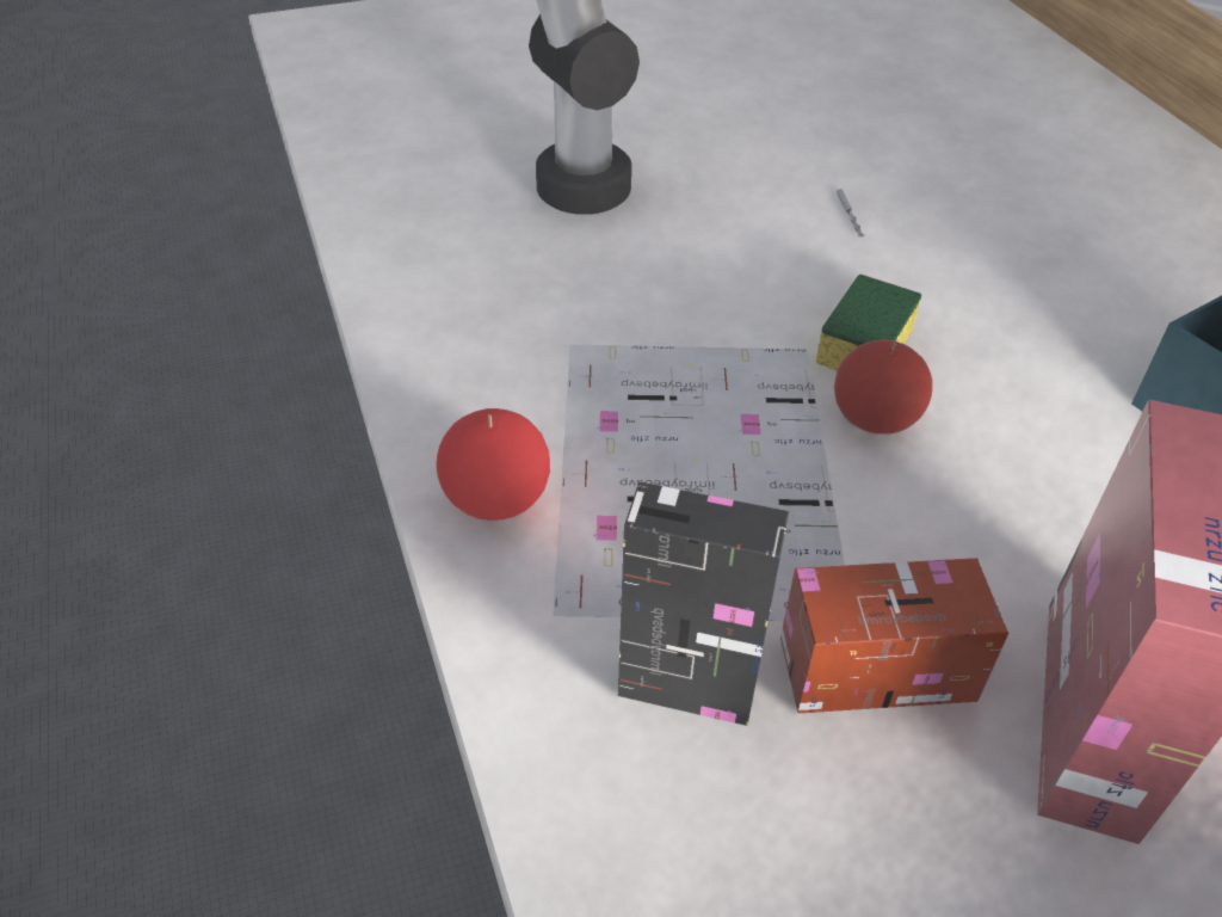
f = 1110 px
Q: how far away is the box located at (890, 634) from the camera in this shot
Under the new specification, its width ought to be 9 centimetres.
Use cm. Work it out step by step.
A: Real span ≈ 9.4 cm
Edges: (889, 563), (899, 706)
Apparent span = √((899 - 889)² + (706 - 563)²) = 143 px
Depth = focal length × real span / apparent span = 1110 × 9.4 / 143 = 73.0 cm
